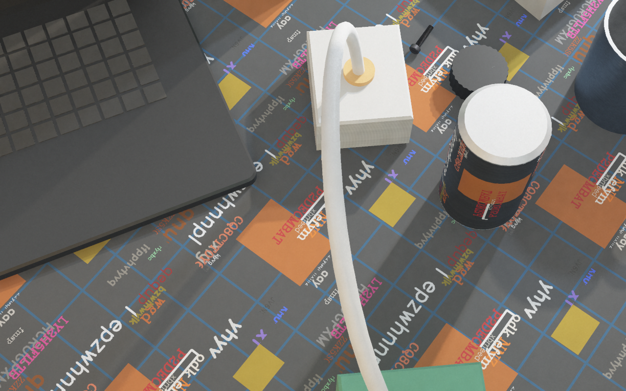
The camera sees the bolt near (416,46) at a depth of 846 millimetres.
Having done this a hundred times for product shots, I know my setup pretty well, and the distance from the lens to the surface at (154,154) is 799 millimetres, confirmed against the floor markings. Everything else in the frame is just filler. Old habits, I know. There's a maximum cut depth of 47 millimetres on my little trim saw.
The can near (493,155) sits 675 millimetres from the camera.
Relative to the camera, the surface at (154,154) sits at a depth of 799 millimetres.
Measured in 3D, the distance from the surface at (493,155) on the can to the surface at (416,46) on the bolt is 202 millimetres.
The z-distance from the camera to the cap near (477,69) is 826 millimetres.
